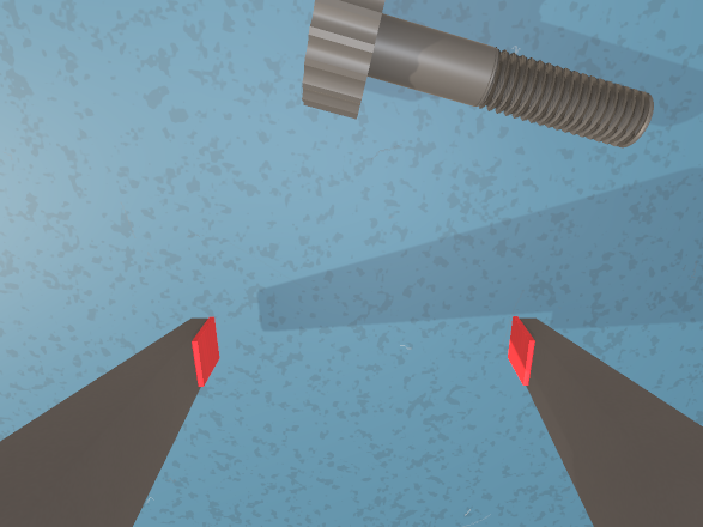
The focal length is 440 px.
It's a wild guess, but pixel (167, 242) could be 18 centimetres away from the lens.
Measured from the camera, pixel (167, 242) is 15.8 centimetres away.
